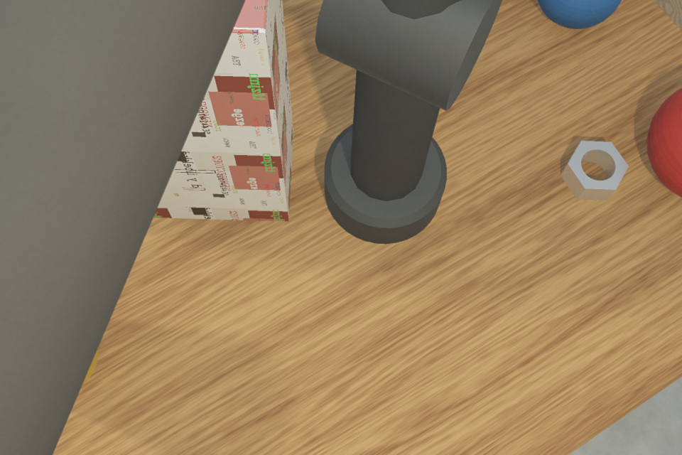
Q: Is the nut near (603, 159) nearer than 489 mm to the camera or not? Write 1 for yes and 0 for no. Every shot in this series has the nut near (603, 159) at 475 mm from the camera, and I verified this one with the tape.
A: 1
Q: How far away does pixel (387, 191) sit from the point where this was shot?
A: ~423 mm
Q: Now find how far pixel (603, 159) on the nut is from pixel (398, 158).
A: ~157 mm
